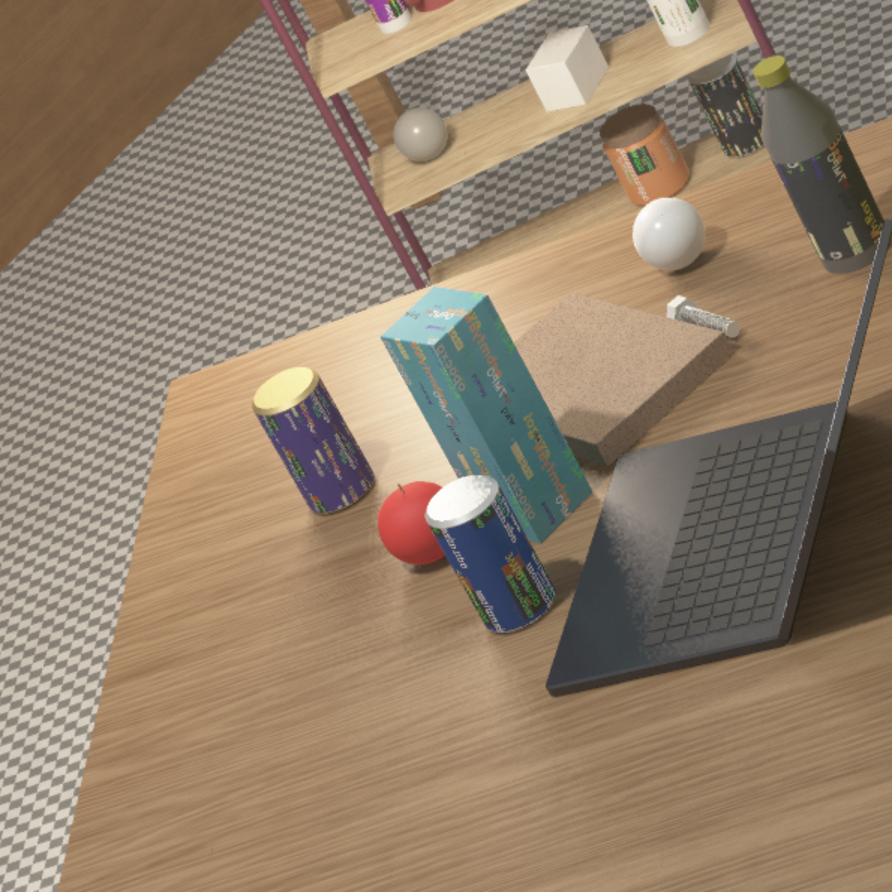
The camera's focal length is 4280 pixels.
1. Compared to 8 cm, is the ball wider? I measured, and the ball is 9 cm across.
yes
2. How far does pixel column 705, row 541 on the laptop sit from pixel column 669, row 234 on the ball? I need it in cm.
63
